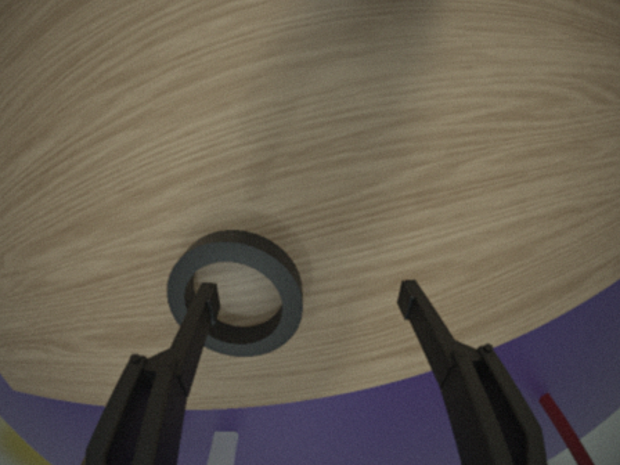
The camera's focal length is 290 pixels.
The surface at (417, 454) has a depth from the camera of 150 centimetres.
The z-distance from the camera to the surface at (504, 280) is 24 centimetres.
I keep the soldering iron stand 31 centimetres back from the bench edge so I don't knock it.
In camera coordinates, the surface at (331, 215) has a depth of 21 centimetres.
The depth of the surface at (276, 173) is 20 centimetres.
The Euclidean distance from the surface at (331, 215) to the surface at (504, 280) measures 19 centimetres.
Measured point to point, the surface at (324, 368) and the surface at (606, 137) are 40 centimetres apart.
